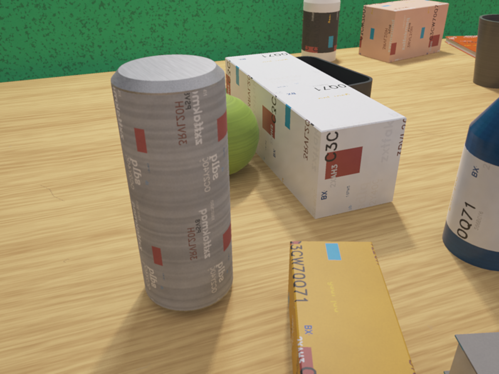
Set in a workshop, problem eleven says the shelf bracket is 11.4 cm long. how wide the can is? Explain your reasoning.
Depth ≈ 22.8 cm
Edge pixels: (129, 190), (228, 174)
Span in pixels = √((228 − 129)² + (190 − 174)²) = 100 px
Focal length ≈ 450 px
Real span = depth × span in pixels / focal length = 22.8 × 100 / 450 = 5.1 cm
